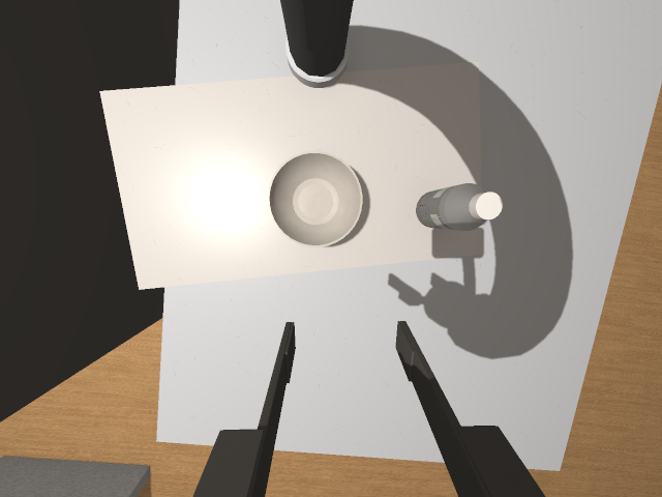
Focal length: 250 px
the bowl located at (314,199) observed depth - 0.396 metres
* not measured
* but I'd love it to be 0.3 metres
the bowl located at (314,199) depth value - 0.396 metres
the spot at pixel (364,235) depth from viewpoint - 0.41 metres
